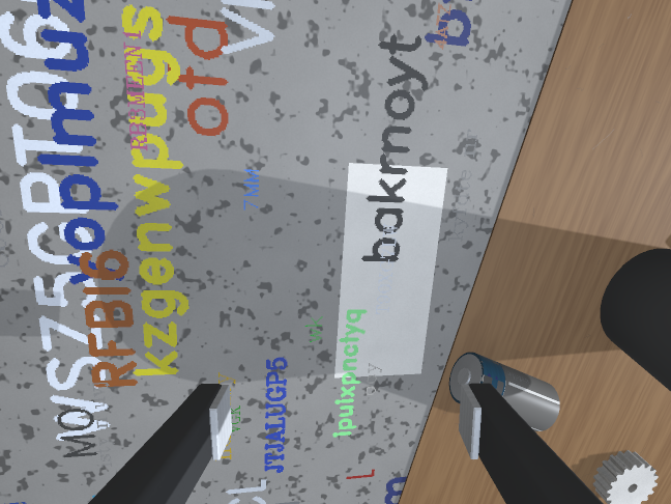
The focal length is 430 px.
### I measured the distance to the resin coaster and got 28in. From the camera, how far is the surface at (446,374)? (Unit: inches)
8.8in

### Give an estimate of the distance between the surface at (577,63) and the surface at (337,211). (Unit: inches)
5in

